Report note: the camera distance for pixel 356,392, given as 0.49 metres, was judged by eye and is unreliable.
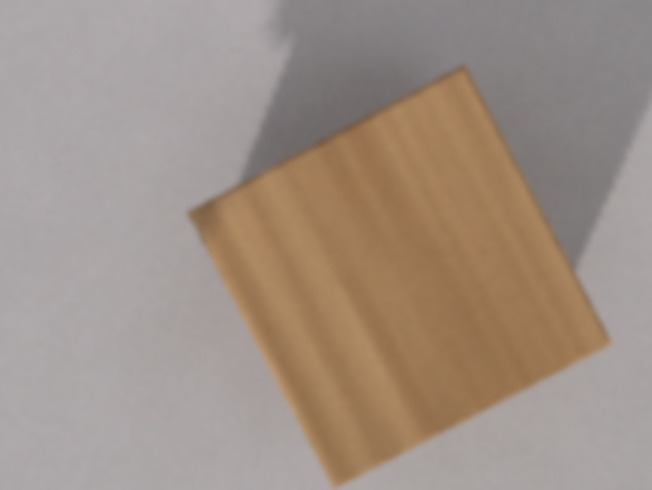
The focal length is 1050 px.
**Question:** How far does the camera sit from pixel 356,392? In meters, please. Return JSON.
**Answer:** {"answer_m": 0.142}

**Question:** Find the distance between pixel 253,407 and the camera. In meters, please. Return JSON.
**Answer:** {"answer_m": 0.186}

